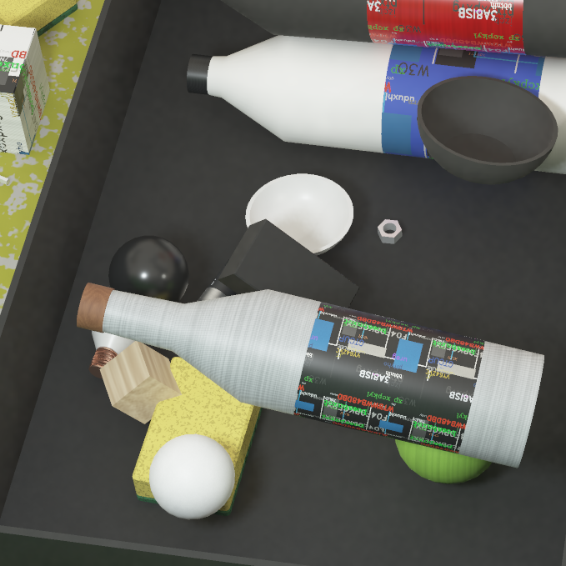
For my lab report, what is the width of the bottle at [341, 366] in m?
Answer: About 0.07 m.
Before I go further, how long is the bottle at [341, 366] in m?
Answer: My estimate is 0.3 m.
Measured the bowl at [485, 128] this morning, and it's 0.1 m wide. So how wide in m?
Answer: 0.1 m, as you mentioned.
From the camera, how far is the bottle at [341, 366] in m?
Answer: 1.41 m from the camera.
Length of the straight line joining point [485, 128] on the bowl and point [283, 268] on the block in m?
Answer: It comes to 0.19 m.
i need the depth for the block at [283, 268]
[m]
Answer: 1.57 m.
